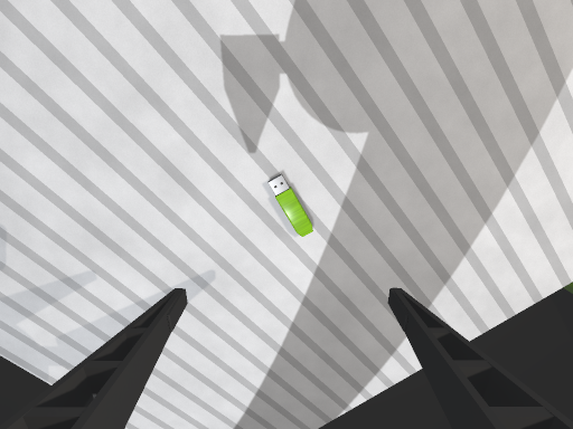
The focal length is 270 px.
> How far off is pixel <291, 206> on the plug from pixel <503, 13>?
About 18.6 cm.
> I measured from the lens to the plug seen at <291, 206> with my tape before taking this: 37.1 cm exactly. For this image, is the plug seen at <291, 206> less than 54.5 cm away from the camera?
Yes.
